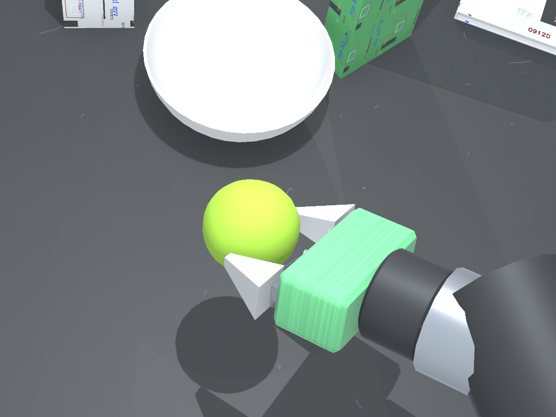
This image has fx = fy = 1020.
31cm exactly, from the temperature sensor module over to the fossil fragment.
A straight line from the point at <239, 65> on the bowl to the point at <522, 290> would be 47cm long.
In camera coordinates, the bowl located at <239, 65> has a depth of 101cm.
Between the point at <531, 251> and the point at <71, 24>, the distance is 49cm.
